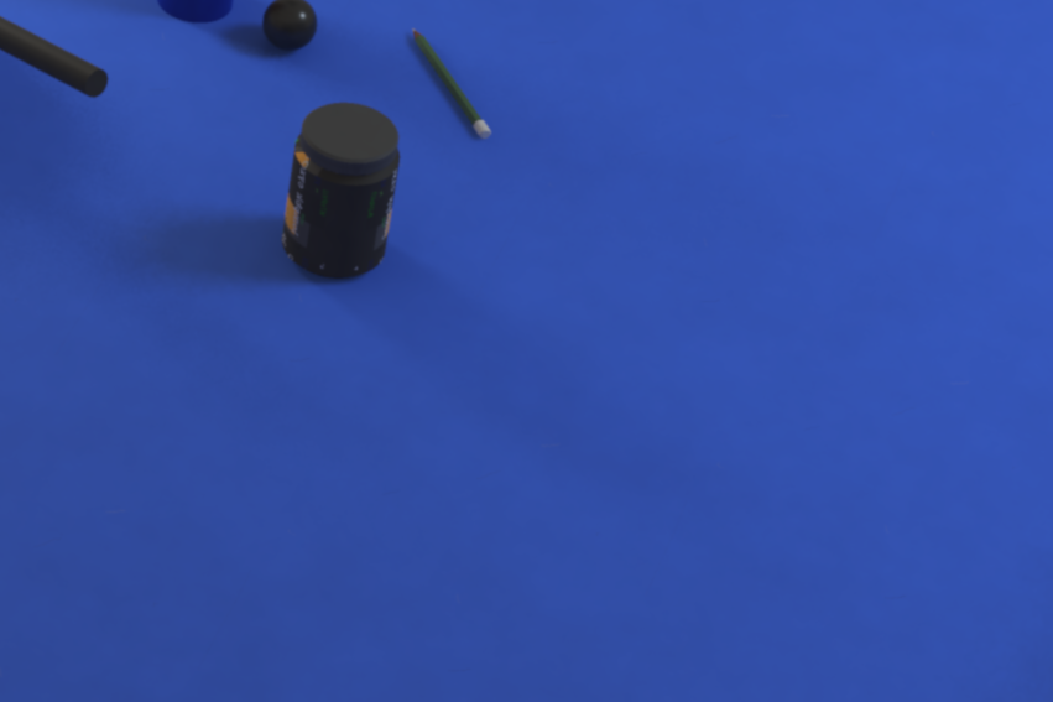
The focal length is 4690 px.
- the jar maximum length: 13 cm.
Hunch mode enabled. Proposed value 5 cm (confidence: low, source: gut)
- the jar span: 13 cm.
